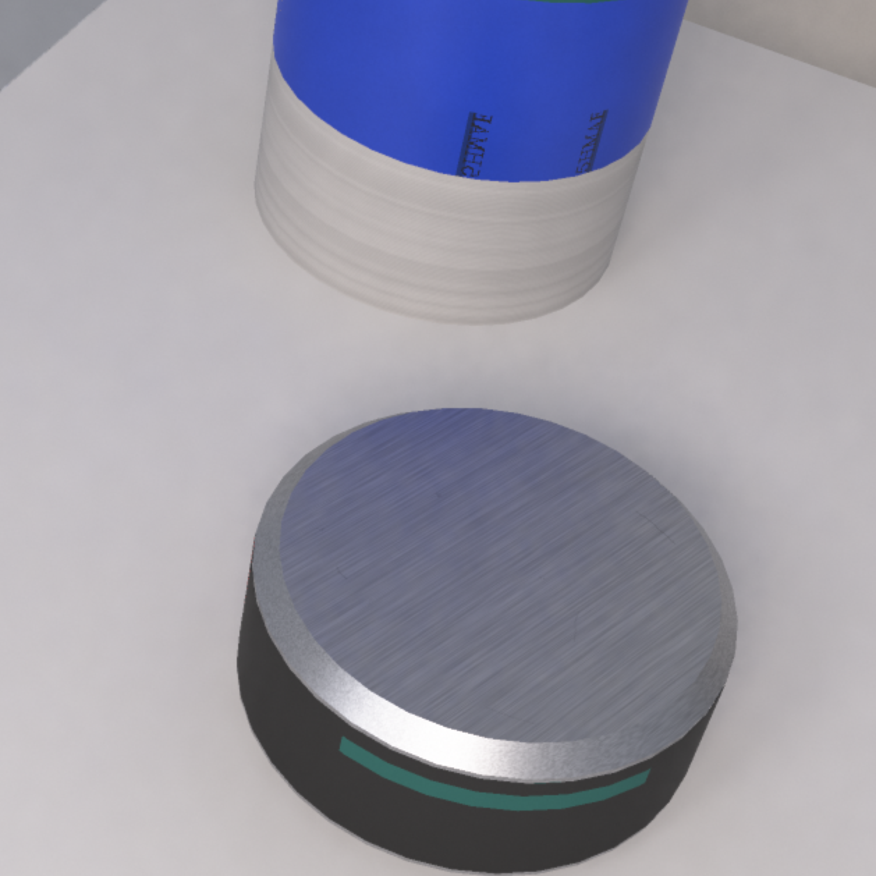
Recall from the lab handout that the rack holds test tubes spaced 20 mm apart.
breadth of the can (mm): 80
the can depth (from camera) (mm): 305
